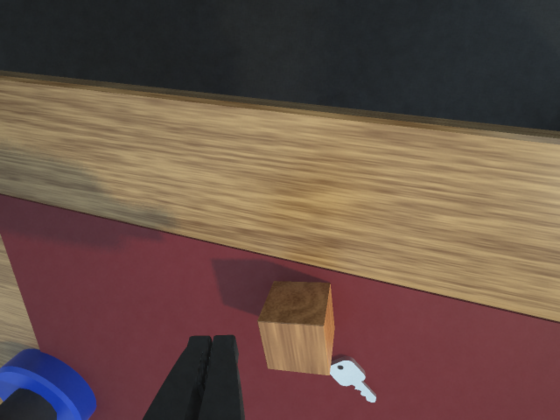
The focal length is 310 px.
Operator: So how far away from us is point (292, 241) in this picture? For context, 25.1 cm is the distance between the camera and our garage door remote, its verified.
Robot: roughly 16.7 cm
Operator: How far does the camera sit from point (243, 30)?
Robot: roughly 89.4 cm
